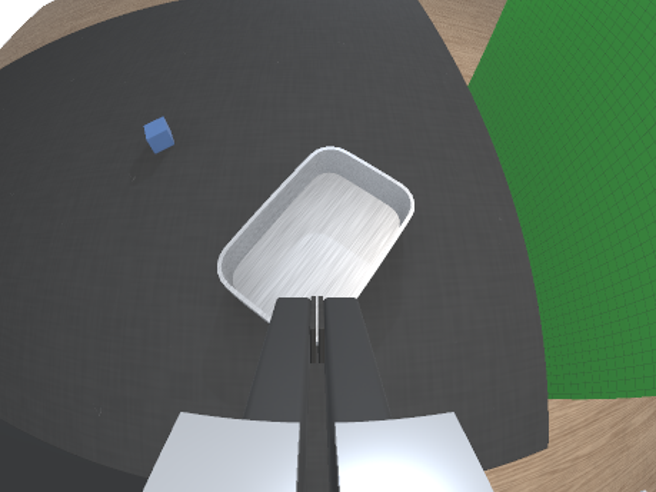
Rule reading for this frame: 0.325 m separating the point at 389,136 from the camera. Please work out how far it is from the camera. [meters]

0.325 m

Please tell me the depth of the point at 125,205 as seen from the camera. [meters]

0.277 m

